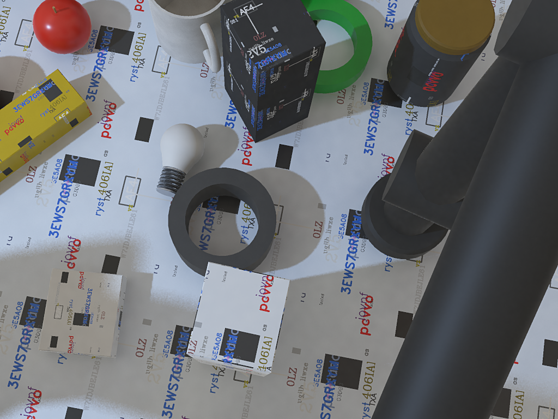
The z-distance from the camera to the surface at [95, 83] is 81.8 centimetres.
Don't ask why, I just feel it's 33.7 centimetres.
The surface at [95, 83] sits 81.8 centimetres from the camera.
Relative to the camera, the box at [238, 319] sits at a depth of 56.4 centimetres.
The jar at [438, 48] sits 70 centimetres from the camera.
